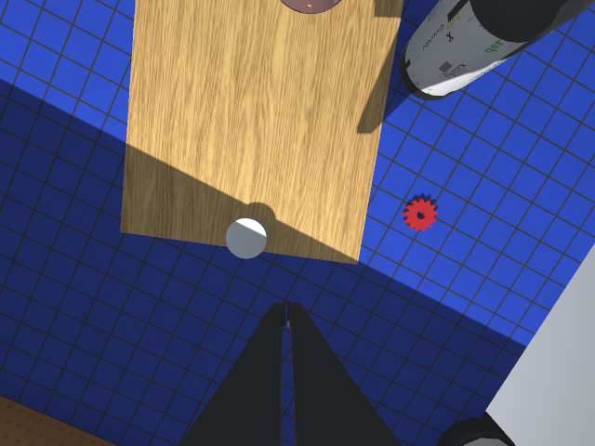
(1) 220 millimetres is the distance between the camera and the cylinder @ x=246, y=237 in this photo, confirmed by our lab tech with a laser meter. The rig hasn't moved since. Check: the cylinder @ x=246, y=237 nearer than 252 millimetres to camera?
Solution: yes
